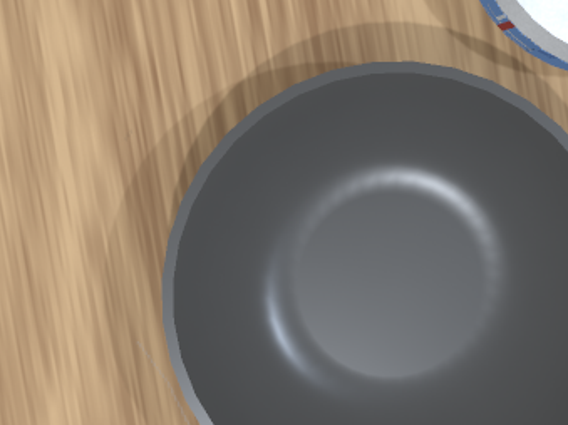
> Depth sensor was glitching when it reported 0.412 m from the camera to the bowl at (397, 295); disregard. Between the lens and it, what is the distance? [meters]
0.459
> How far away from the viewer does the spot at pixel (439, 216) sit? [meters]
0.457
